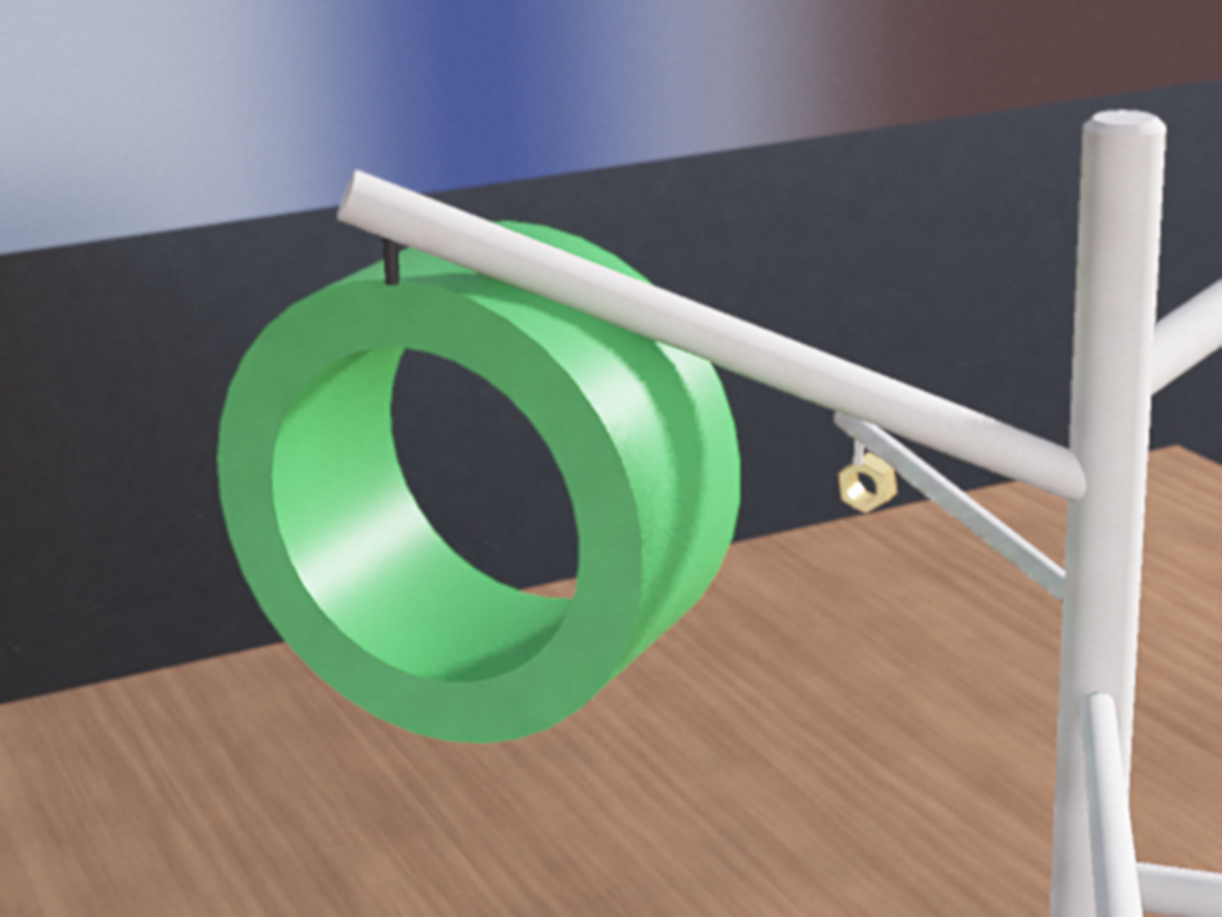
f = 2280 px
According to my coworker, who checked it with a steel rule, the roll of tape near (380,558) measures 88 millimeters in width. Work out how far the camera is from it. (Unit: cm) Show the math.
Actual size ≈ 8.8 cm (given)
Opposite edges: (225, 415), (696, 600)
Size in the image = √((696 − 225)² + (600 − 415)²) = 506 px
Depth = focal length × actual size / size in the image = 2280 × 8.8 / 506 = 39.7 cm
